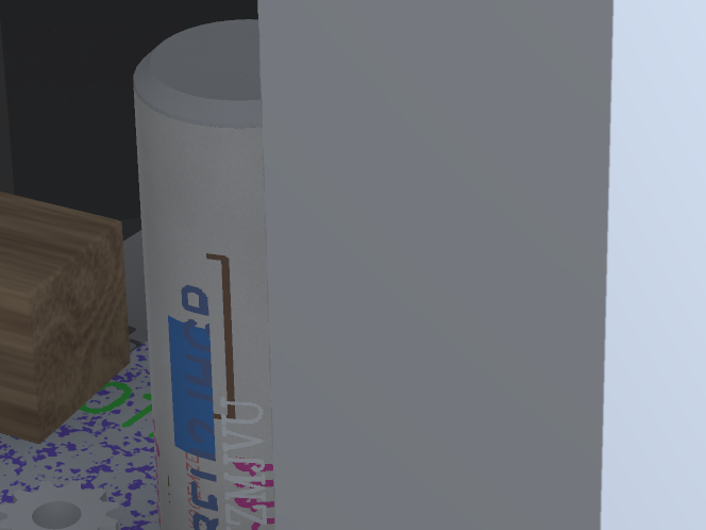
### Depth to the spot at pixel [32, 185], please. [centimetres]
184

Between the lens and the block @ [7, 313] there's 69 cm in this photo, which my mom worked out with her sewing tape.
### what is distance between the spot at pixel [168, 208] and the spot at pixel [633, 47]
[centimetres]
19.2

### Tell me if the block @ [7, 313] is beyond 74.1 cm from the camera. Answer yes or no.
no

